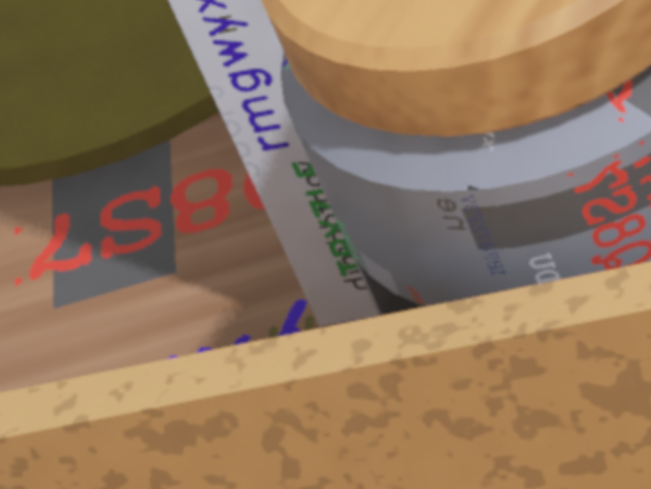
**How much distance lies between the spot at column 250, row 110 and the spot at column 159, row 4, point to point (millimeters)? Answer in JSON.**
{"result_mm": 102}

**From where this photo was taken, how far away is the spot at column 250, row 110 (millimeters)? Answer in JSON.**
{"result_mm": 642}

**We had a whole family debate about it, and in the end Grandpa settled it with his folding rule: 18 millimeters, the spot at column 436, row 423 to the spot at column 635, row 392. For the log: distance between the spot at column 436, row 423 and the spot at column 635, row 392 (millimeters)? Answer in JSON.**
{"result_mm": 18}

